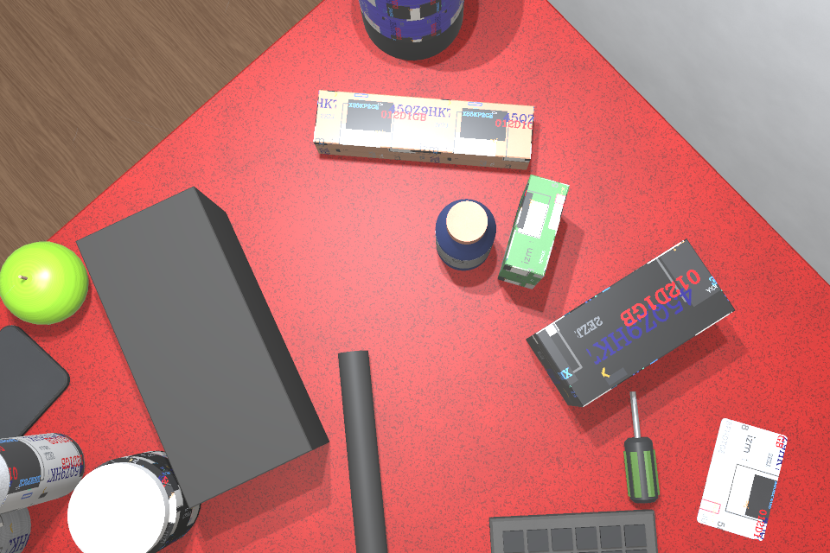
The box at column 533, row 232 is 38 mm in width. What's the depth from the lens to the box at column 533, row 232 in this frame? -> Depth: 772 mm.
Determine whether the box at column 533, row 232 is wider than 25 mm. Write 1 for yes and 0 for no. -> 1
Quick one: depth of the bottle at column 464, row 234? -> That's 761 mm.
